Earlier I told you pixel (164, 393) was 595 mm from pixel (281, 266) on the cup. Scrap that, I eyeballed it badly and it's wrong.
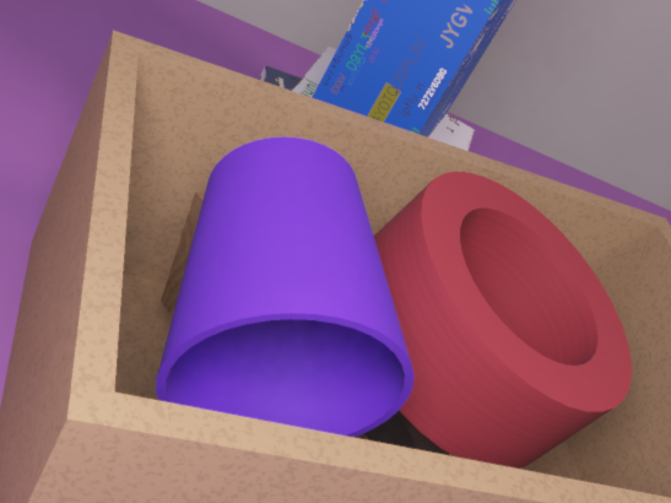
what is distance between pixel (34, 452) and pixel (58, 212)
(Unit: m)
About 0.136 m
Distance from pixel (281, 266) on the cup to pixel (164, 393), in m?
About 0.056 m
